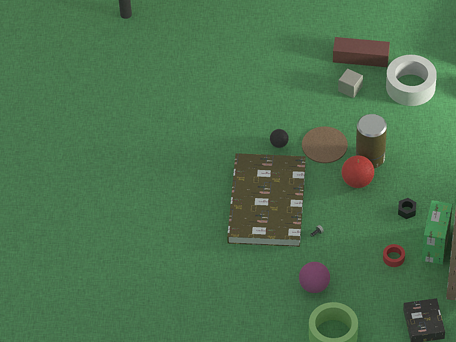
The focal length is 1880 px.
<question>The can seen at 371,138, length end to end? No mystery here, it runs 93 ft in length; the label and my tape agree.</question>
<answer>That 93 ft doesn't fit this picture. I'd estimate 0.3 ft.</answer>
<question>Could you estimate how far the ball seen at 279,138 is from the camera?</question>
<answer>Approx. 13.8 ft</answer>
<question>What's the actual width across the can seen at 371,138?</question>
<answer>Approx. 0.2 ft</answer>
